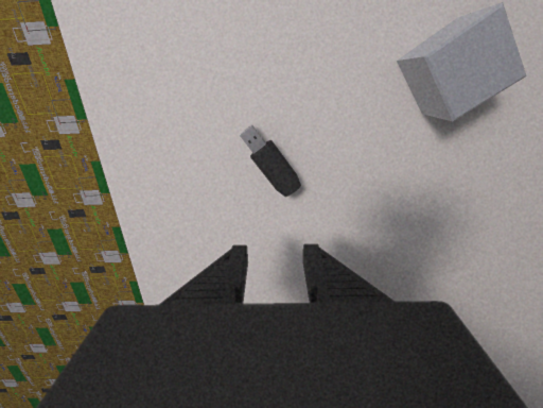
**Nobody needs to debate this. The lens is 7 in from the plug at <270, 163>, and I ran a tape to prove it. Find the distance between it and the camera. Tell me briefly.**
Depth: 7 in.

